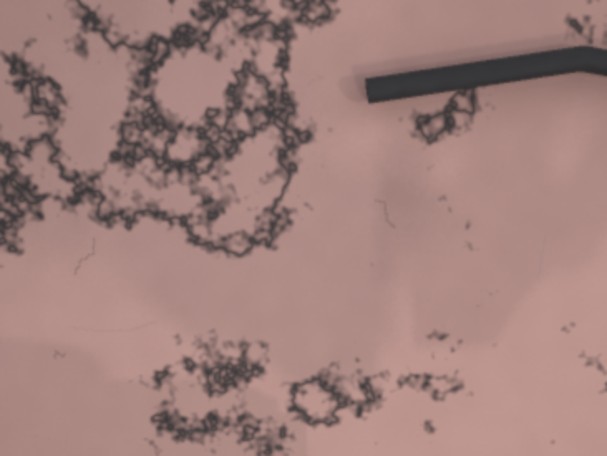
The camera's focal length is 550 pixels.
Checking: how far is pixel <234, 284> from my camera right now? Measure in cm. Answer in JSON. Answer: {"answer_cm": 14.3}
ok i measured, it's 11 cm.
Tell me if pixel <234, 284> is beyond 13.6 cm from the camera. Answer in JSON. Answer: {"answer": false}
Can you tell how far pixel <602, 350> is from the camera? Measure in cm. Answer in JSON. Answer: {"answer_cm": 10.4}
